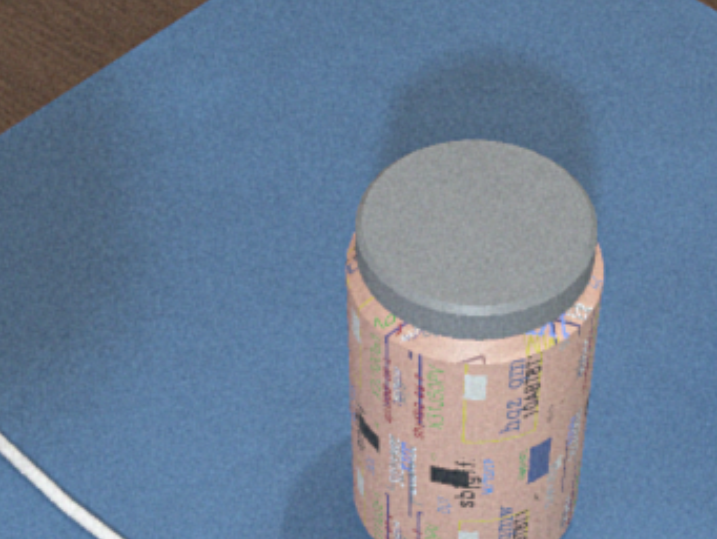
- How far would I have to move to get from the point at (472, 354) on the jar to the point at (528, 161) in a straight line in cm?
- 6.8 cm
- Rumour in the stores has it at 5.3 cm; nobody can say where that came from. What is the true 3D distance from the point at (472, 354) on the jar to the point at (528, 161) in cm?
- 6.8 cm
